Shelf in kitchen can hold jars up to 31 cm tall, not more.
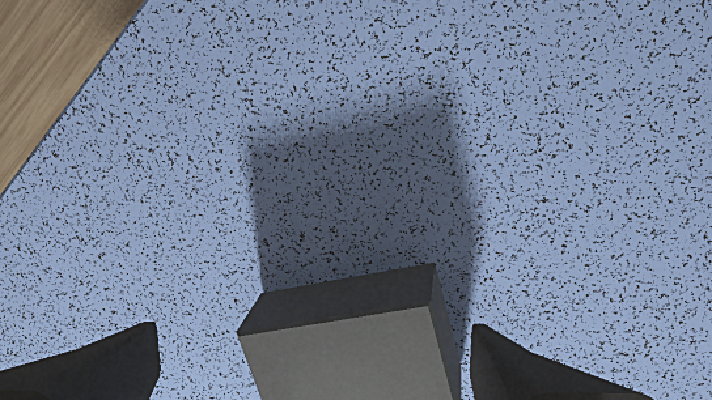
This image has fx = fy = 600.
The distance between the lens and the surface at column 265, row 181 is 24.6 cm.
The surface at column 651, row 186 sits 22.1 cm from the camera.
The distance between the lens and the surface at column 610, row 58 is 20.8 cm.
